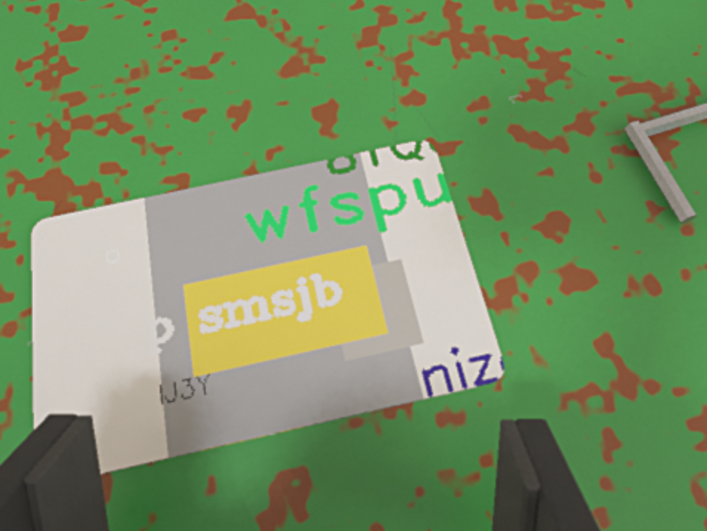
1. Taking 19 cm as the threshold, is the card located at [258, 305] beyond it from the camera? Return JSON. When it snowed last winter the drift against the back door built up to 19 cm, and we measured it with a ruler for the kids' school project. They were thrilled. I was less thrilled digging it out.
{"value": false}
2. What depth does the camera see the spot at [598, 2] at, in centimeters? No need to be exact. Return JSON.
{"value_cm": 15}
